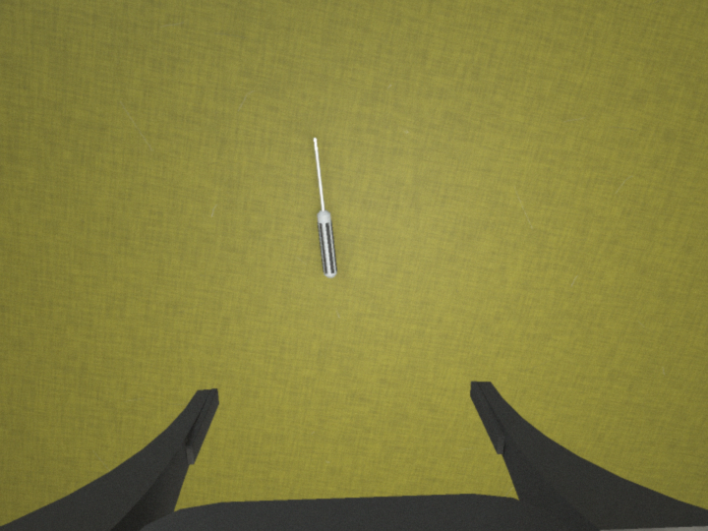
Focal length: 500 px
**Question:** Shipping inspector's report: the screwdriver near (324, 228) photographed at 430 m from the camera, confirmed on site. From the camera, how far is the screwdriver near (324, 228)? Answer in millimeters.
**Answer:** It looks closer to 434 mm, so I'd double-check that 430 m.

